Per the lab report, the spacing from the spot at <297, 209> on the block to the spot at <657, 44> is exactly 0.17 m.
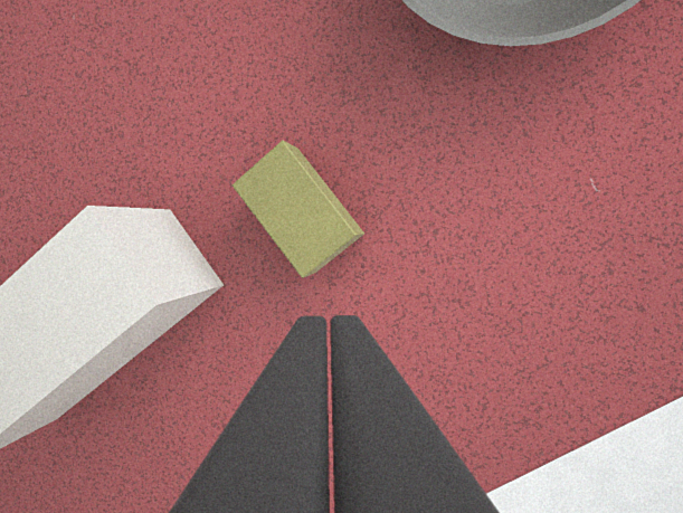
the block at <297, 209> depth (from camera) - 0.212 m
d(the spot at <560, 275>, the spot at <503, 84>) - 0.091 m
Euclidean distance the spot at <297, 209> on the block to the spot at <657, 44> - 0.17 m
